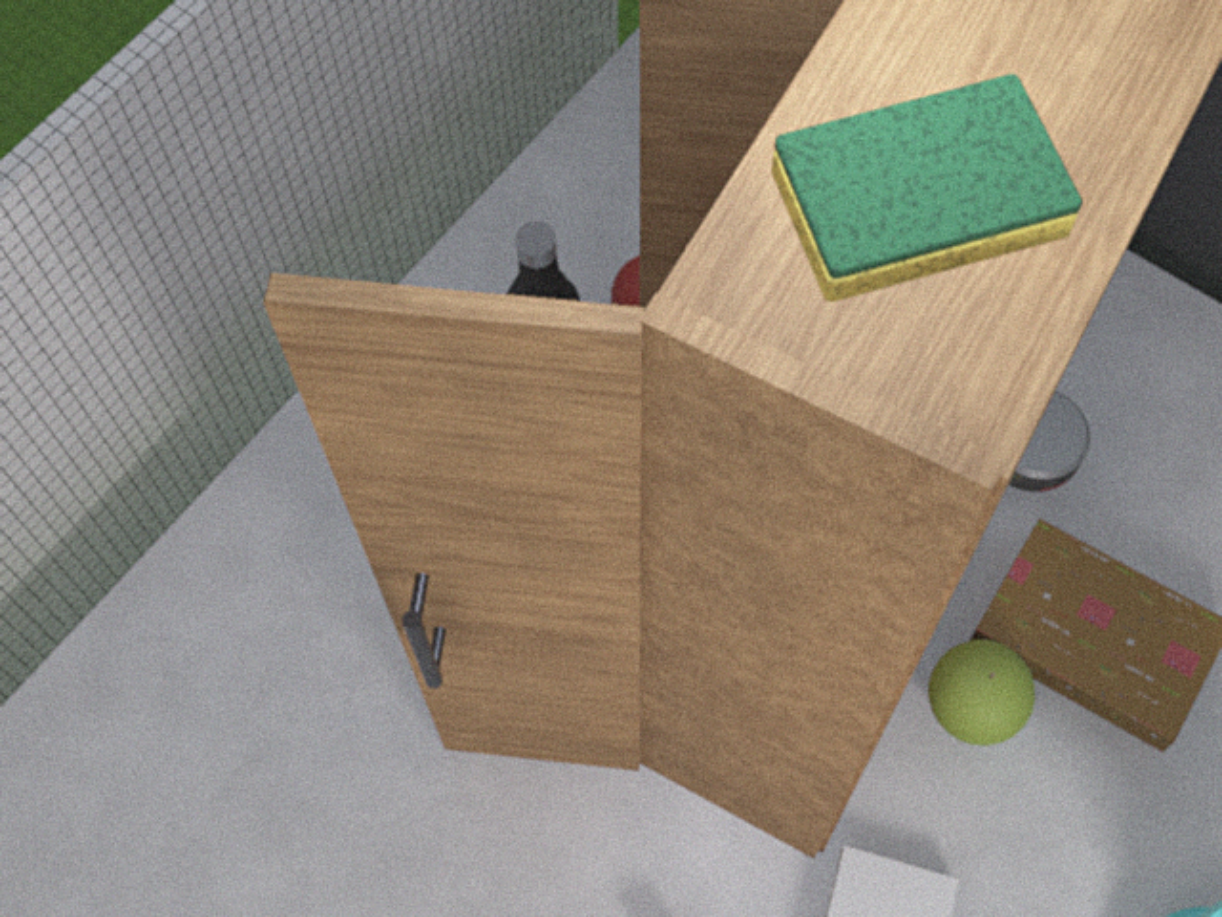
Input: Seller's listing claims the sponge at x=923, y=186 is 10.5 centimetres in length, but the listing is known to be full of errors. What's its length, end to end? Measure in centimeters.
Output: 10.9 centimetres.
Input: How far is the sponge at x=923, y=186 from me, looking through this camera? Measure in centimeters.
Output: 64.3 centimetres.
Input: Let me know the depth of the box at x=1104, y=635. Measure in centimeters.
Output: 127.1 centimetres.
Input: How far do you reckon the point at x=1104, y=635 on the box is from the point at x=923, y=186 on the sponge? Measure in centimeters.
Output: 72.3 centimetres.
